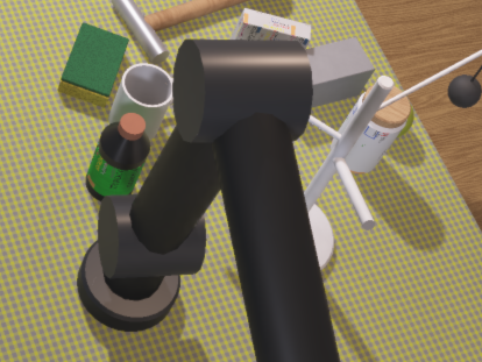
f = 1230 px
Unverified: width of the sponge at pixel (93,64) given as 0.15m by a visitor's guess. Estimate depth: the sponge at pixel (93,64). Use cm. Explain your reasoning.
Actual size ≈ 6.6 cm
Edge pixels: (68, 56), (117, 73)
Apparent size = √((117 - 68)² + (73 - 56)²) = 52 px
Distance from the camera = focal length · actual size / apparent size = 1230 · 6.6 / 52 = 156.1 cm
